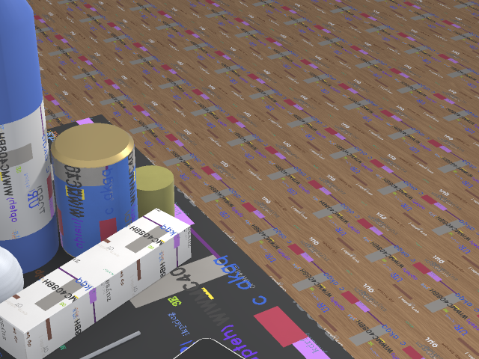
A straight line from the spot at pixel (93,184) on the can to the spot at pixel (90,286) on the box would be 9.2 cm long.
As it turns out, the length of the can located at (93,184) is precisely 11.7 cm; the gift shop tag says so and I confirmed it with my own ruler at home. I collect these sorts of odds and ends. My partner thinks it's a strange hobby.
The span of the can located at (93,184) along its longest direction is 11.7 cm.
